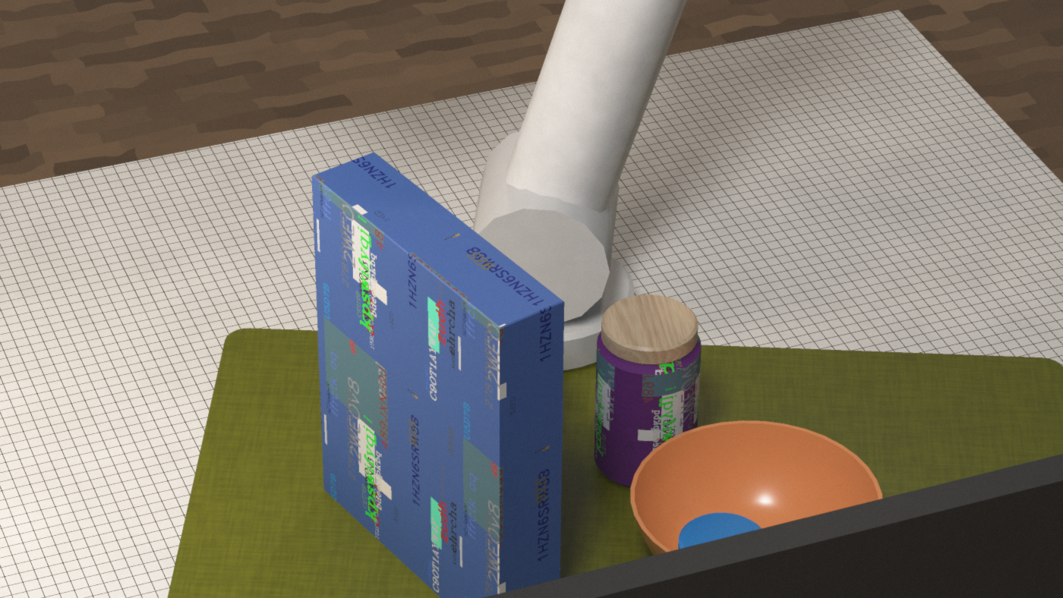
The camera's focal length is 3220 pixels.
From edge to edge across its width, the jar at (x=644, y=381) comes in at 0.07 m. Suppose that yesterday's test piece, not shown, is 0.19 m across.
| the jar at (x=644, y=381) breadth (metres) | 0.07 |
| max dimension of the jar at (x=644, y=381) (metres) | 0.11 |
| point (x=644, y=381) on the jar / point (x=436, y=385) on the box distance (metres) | 0.19 |
